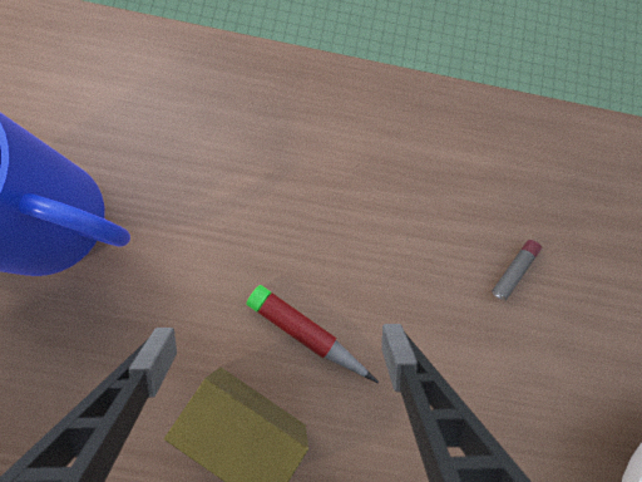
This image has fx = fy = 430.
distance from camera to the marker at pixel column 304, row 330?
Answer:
26 cm
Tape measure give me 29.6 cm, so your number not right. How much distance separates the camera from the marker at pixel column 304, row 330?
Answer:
29.6 cm
